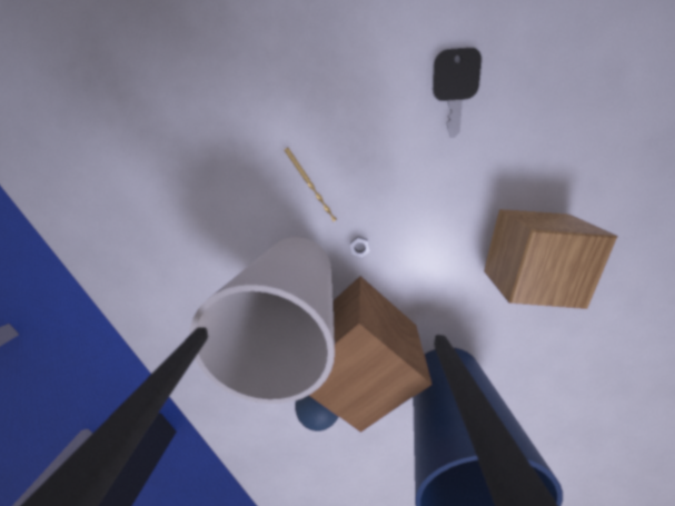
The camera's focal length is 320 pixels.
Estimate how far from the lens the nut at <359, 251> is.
Around 23.2 centimetres
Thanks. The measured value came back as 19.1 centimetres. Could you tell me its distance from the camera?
19.1 centimetres
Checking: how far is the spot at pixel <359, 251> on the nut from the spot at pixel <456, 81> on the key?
Around 10 centimetres
